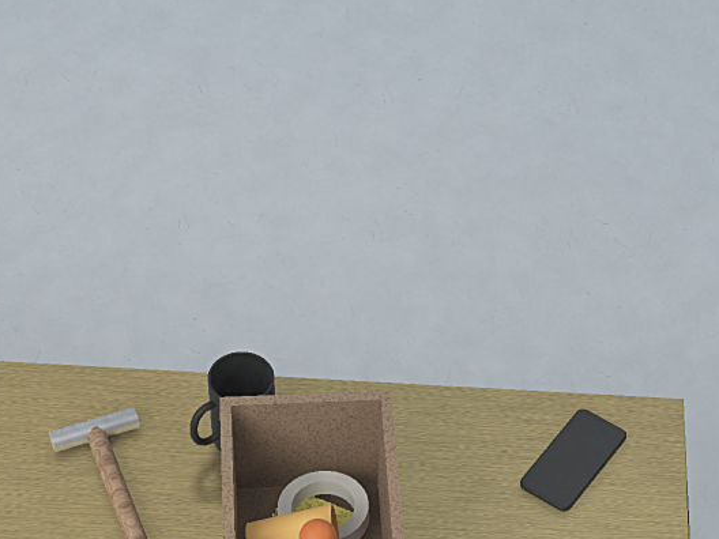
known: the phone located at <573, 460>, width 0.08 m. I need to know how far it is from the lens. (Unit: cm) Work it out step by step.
True size ≈ 8.0 cm (your figure)
Endpoints: (552, 442), (595, 477)
Size in pixels = √((595 - 552)² + (477 - 442)²) = 55 px
Focal length ≈ 1940 px
Distance = focal length · true size / size in pixels = 1940 · 8.0 / 55 = 282.2 cm
